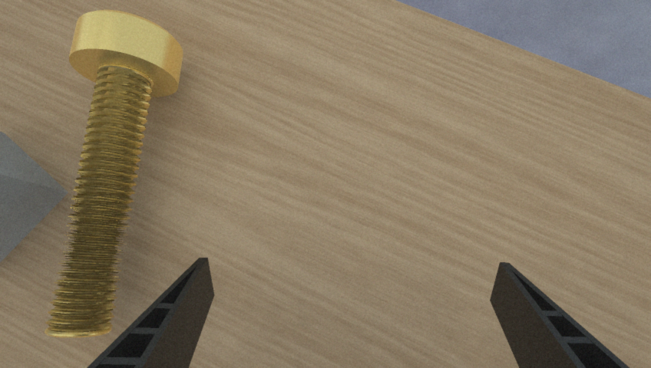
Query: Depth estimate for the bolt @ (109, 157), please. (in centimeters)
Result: The z-distance from the camera to the bolt @ (109, 157) is 13.3 centimetres.
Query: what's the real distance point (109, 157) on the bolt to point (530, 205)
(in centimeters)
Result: Measured in 3D, the distance from point (109, 157) on the bolt to point (530, 205) is 16.4 centimetres.
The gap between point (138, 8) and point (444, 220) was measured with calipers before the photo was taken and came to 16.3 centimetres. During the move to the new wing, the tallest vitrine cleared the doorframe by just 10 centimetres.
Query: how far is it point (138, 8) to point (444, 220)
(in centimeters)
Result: In the real scene, point (138, 8) and point (444, 220) are separated by 16.3 centimetres, point to point.
